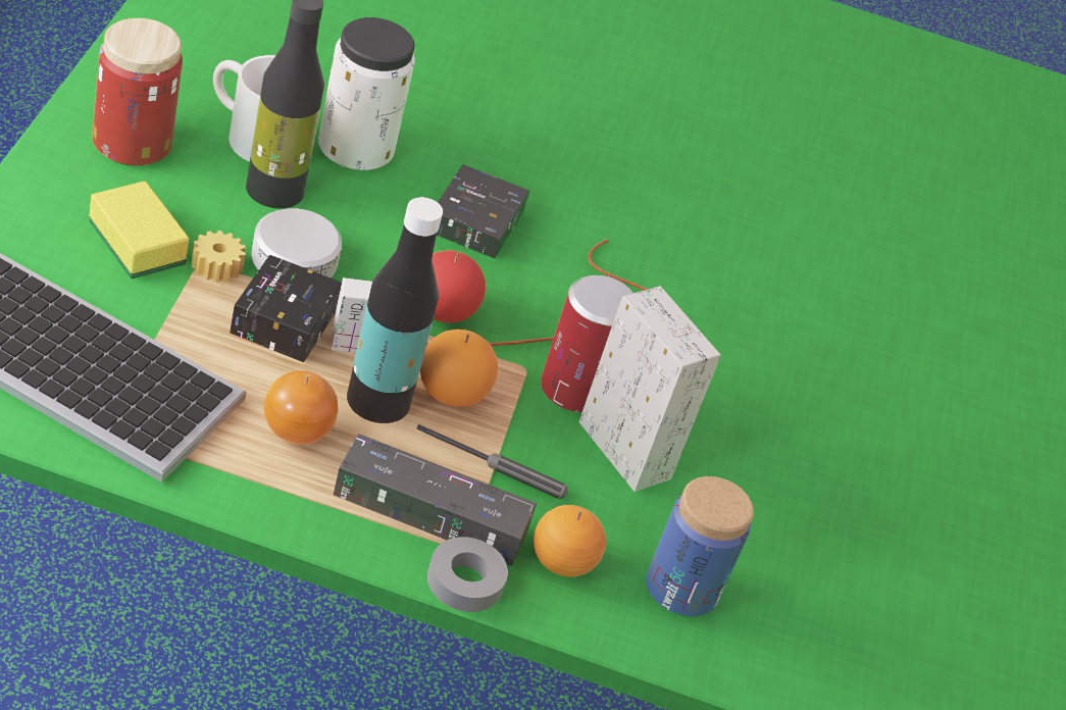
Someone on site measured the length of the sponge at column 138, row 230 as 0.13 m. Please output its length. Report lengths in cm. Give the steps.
Real span ≈ 13.0 cm, as given
So the length is 13.0 cm.
